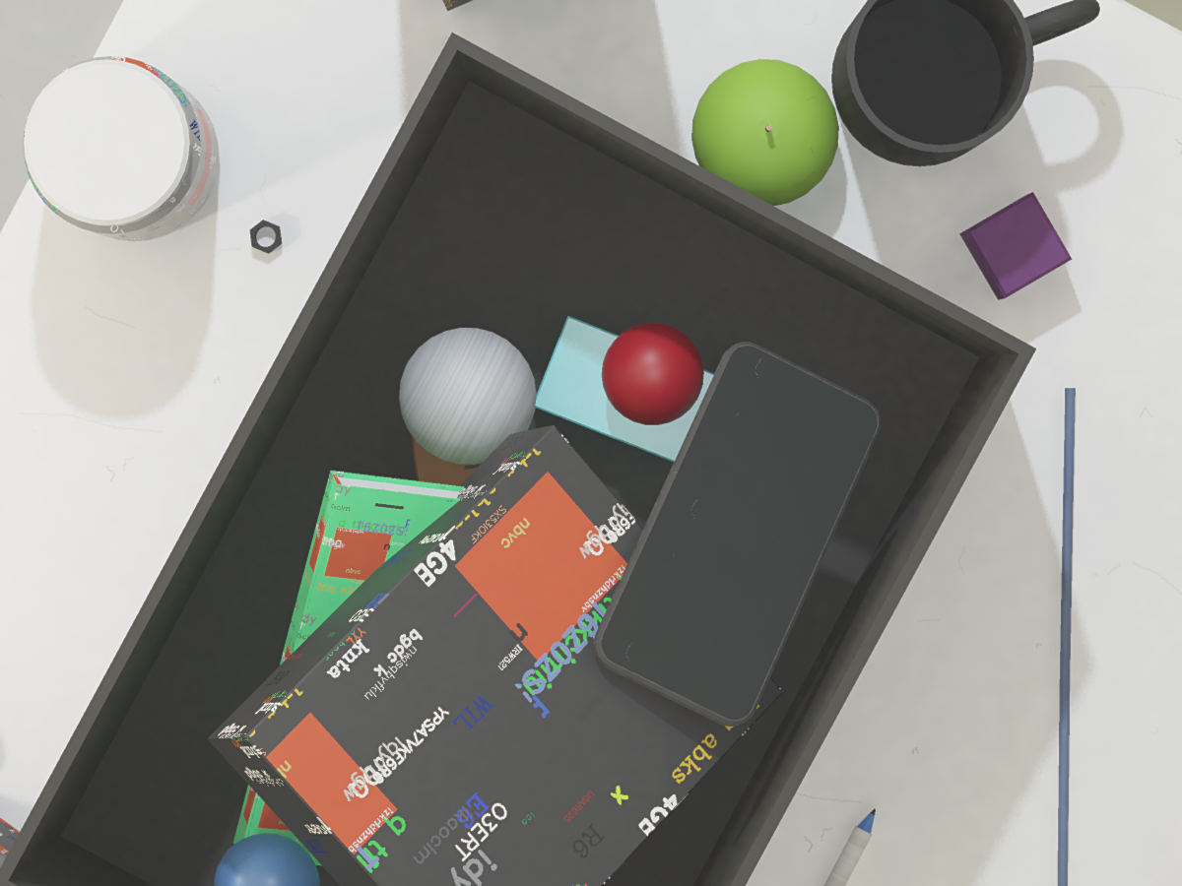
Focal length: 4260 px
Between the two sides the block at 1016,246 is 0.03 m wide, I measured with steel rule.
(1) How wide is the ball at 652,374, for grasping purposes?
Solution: 0.04 m wide.
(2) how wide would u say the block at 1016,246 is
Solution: 0.03 m, as you mentioned.
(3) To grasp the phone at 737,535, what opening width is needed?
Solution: 0.06 m wide.
